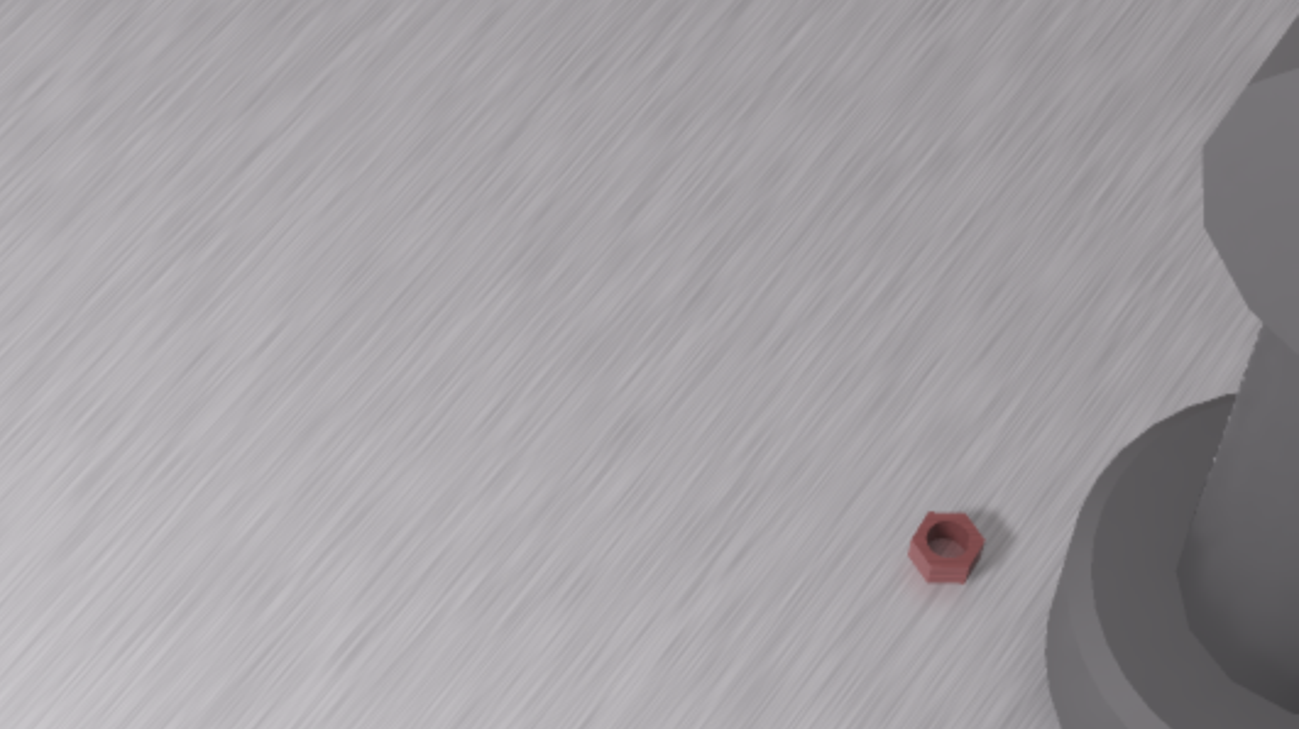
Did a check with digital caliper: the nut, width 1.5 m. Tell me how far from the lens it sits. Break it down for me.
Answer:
1.5 m can't be right, so I'll go by the picture.
Real span ≈ 1.5 cm
Endpoints: (908, 547), (982, 547)
Span in pixels = 982 − 908 = 74 px
Focal length ≈ 3020 px
Distance from the camera = focal length × real span / span in pixels = 3020 × 1.5 / 74 = 61.2 cm
